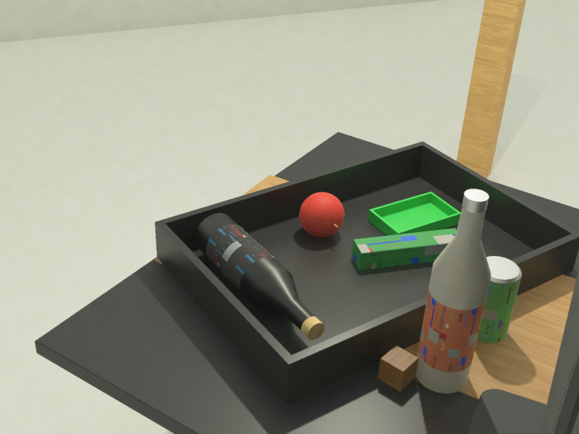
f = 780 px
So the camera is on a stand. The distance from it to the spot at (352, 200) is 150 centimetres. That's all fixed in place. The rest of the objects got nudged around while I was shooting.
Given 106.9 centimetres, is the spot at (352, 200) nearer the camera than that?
Nope.

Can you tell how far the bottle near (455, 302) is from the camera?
99.2 centimetres.

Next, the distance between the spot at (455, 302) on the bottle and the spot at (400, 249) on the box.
31.9 centimetres.

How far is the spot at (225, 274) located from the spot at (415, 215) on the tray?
41.3 centimetres.

